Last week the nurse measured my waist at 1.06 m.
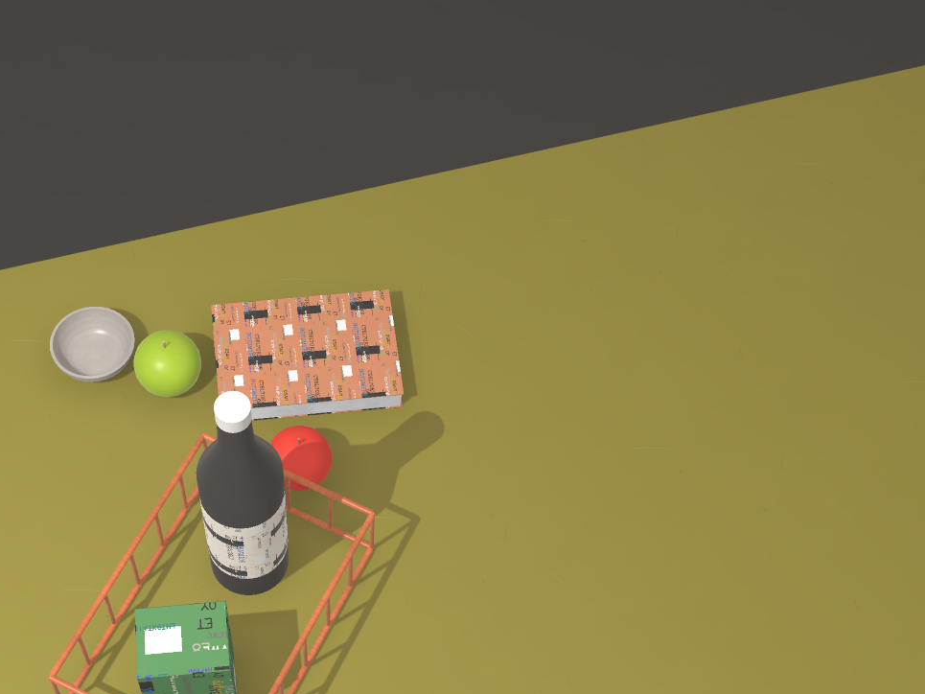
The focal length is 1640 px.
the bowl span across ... 0.09 m
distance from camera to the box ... 1.41 m
